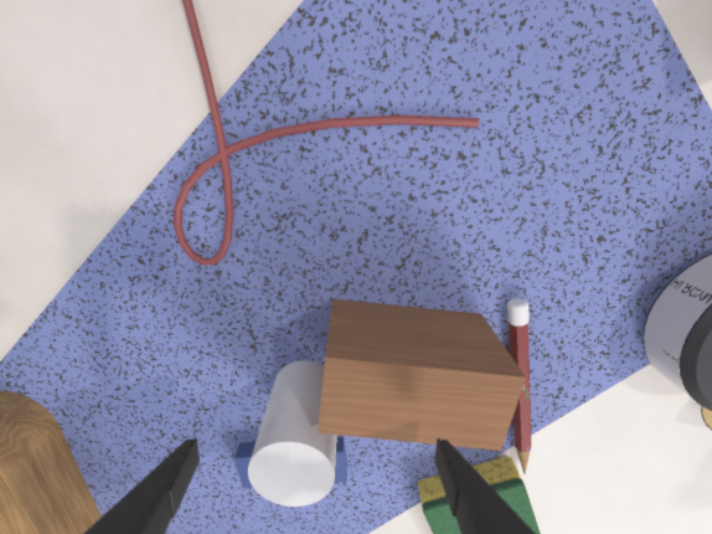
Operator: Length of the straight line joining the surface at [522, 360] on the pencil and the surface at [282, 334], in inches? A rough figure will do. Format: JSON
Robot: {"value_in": 5}
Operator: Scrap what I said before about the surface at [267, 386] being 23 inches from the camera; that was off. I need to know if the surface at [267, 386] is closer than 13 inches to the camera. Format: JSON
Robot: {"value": true}
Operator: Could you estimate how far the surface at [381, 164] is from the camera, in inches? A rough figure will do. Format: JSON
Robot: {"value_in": 8}
